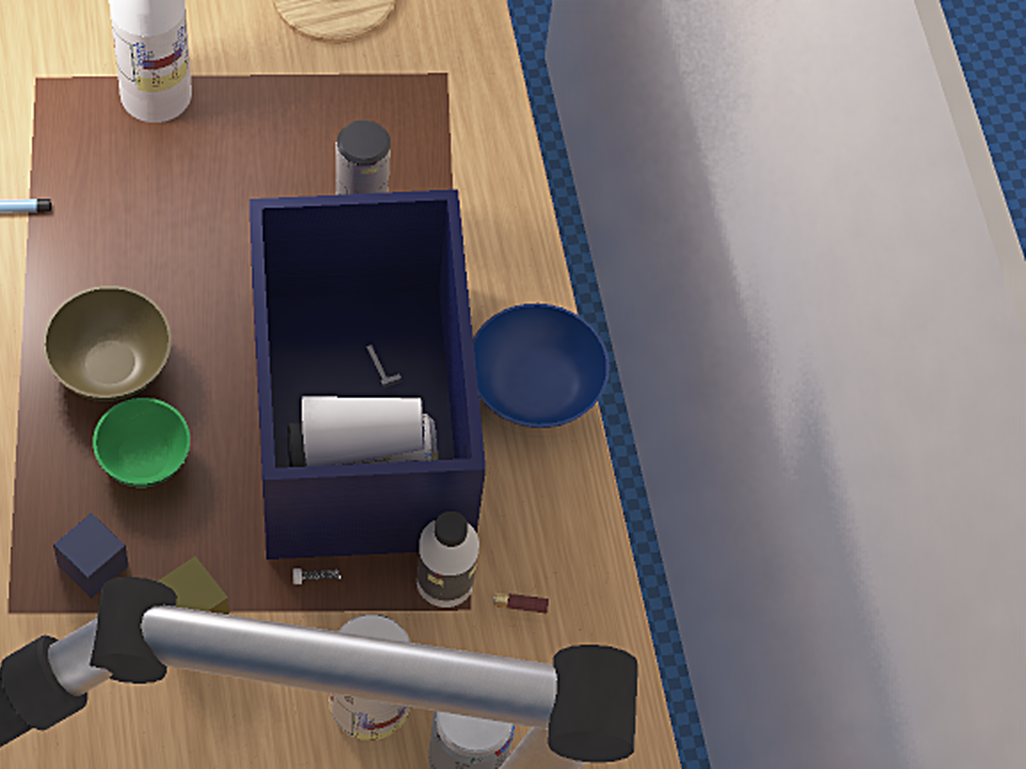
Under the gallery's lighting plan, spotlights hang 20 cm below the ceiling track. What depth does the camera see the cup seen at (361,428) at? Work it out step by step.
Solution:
Physical size ≈ 10.9 cm
Edge pixels: (304, 431), (423, 431)
Apparent size = 423 − 304 = 119 px
Focal length ≈ 2460 px
Depth = focal length × physical size / apparent size = 2460 × 10.9 / 119 = 225.3 cm
